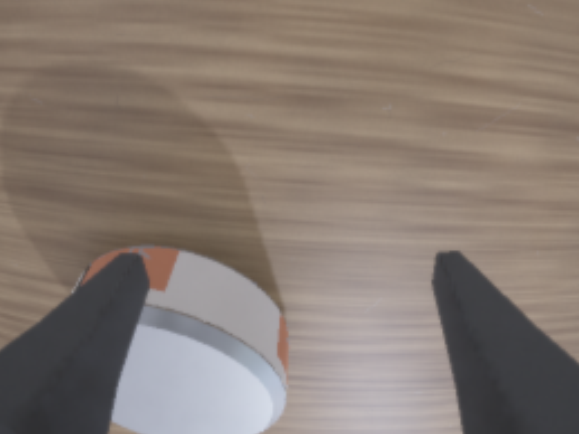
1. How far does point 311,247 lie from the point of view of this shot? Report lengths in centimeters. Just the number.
15.1
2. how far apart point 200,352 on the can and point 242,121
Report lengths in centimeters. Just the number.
6.8
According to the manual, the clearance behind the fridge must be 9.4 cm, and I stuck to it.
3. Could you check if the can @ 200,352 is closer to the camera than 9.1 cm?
no
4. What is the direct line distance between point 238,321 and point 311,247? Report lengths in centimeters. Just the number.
3.4
